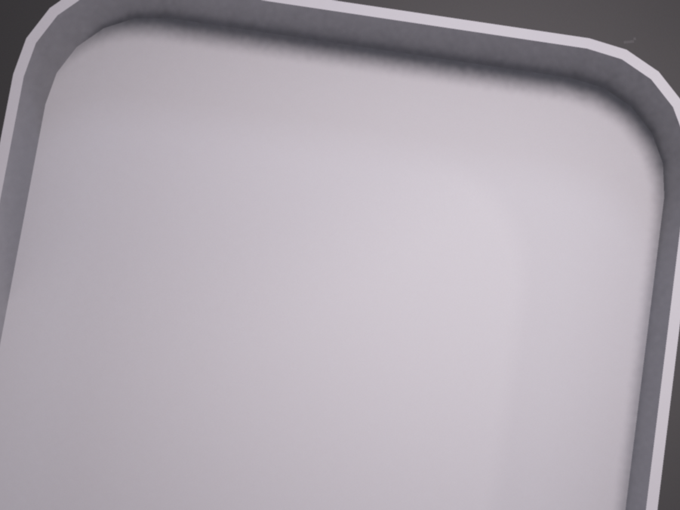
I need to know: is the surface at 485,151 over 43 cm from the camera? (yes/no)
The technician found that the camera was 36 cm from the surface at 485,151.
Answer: no
